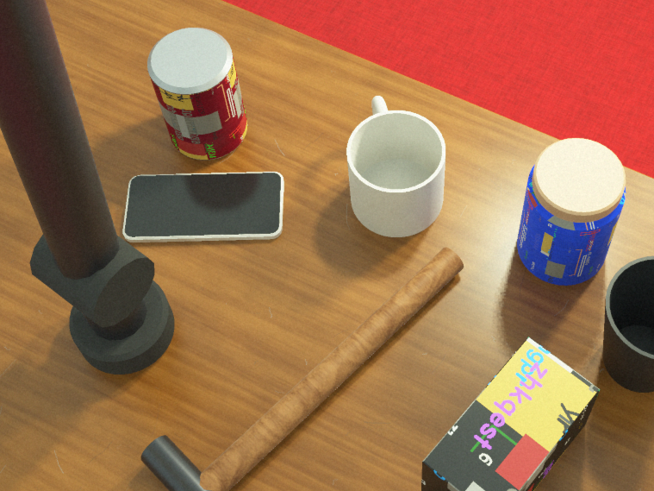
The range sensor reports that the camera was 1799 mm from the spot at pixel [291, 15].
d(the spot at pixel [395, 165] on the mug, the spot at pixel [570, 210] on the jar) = 206 mm
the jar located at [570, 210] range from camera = 769 mm
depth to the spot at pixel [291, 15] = 1799 mm
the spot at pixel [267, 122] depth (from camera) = 967 mm
